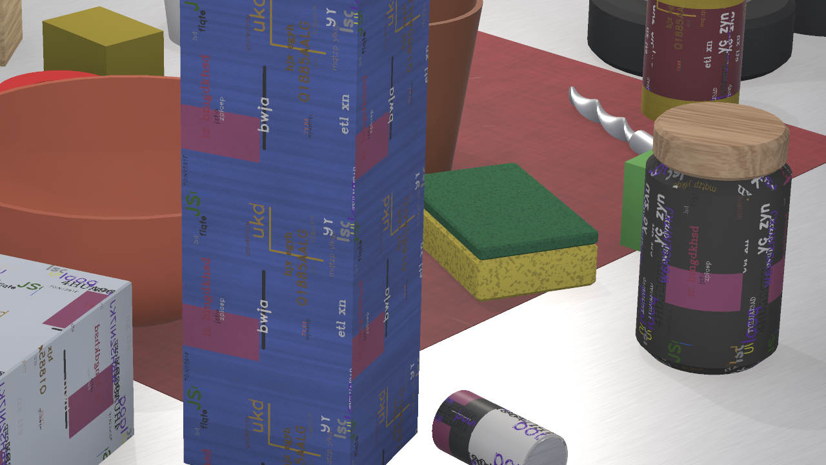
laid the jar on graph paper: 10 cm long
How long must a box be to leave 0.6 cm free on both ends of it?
11.2 cm

